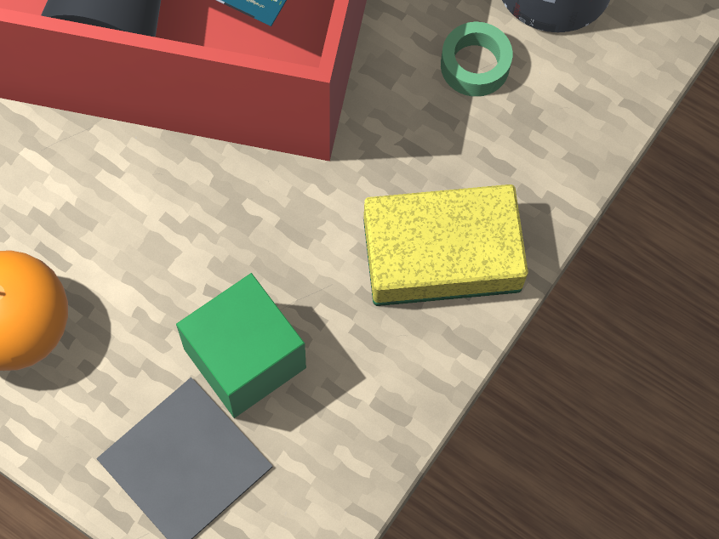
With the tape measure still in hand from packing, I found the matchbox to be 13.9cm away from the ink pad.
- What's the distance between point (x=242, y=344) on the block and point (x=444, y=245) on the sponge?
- 15cm
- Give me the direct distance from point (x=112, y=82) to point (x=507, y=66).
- 27.2cm
